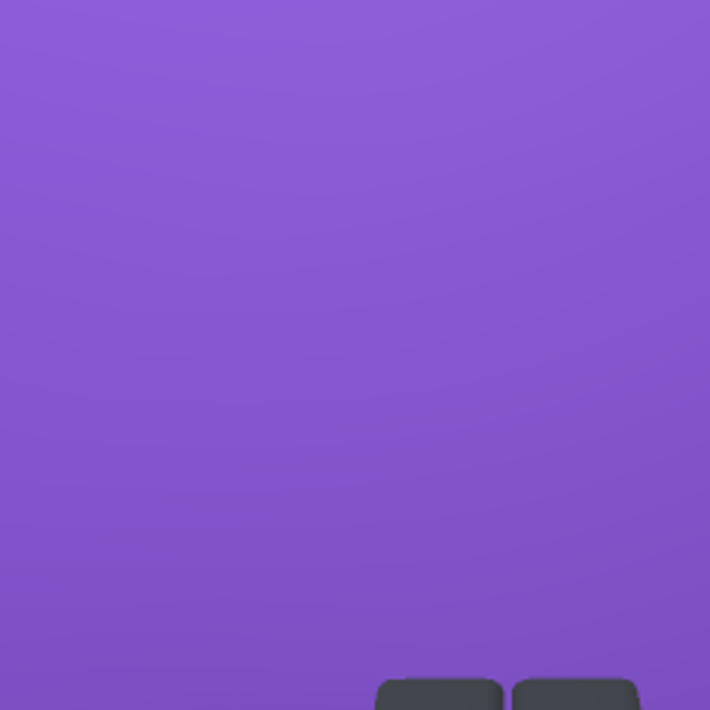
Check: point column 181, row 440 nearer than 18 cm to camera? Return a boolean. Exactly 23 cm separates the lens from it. False
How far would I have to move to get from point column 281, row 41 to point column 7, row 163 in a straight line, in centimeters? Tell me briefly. The straight-line distance between point column 281, row 41 and point column 7, row 163 is 6 cm.
